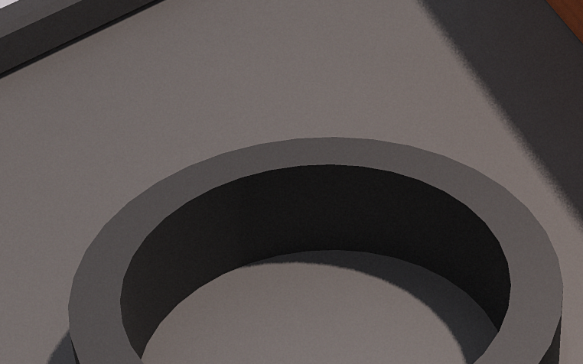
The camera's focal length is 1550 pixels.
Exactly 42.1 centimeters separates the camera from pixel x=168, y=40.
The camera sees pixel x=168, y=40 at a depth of 42.1 centimeters.
